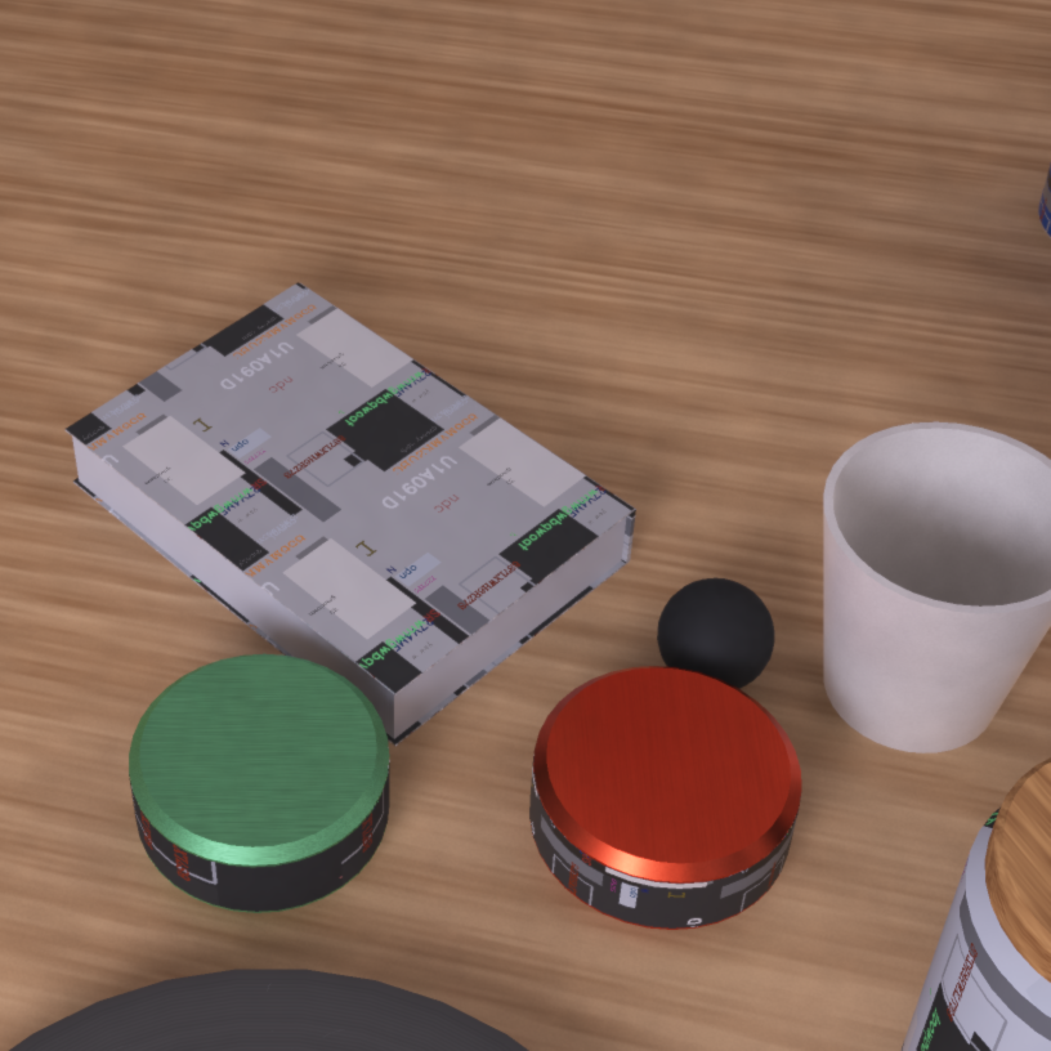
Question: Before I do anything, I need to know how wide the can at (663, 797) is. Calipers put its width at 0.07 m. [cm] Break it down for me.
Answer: True size = 7.0 cm, as given
Answer: 7.0 cm
